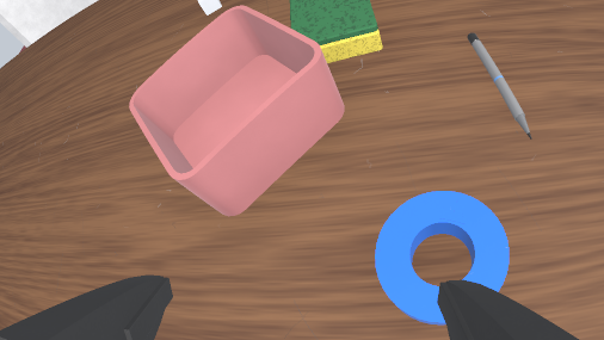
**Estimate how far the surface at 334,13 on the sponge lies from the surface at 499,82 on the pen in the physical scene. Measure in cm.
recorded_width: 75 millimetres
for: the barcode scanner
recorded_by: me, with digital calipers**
13 cm

